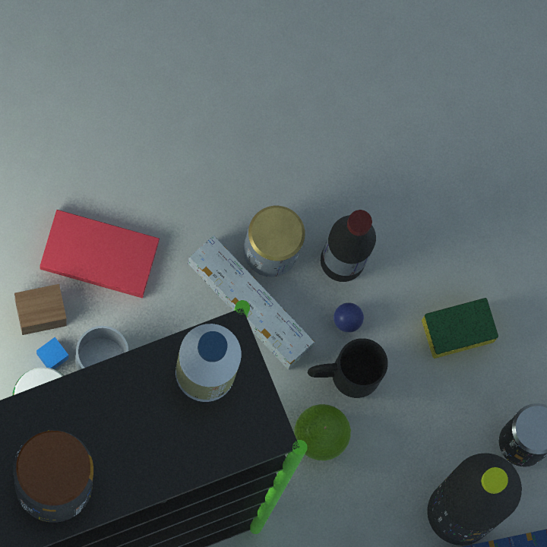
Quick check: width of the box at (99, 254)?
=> The box at (99, 254) has a width of 0.08 metres.
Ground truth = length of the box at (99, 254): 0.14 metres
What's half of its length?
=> That would be 0.07 metres.
